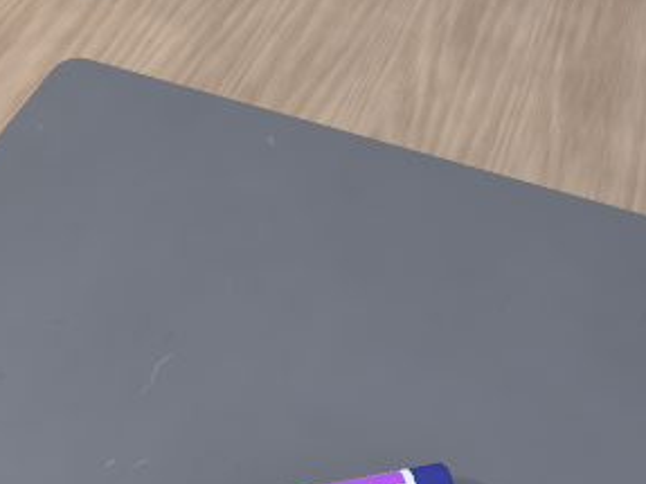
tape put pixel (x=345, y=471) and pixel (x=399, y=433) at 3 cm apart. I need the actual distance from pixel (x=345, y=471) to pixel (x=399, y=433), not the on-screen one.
3 cm.
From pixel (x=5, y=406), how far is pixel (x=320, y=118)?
~23 cm.
